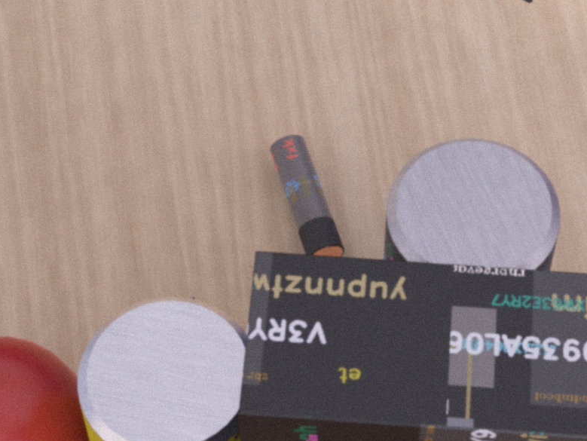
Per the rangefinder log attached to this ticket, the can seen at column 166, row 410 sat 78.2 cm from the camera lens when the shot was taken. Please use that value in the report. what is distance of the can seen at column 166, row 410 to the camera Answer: 78.2 cm
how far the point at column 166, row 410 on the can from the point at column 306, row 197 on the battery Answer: 18.6 cm
